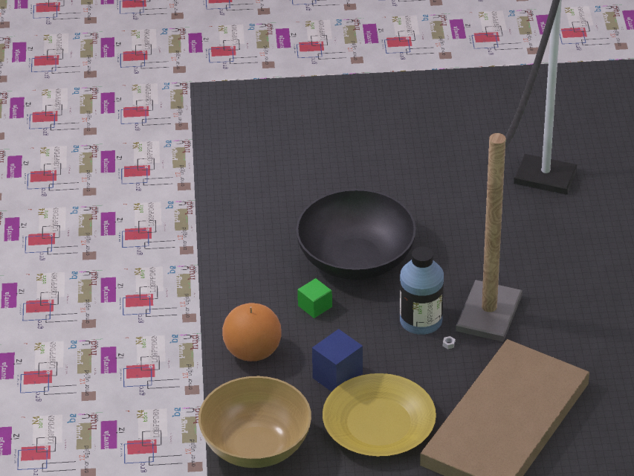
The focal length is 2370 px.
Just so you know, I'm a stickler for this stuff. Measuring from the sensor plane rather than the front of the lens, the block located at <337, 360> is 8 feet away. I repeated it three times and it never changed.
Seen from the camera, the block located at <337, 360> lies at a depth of 8 feet.
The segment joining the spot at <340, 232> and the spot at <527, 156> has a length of 0.8 feet.
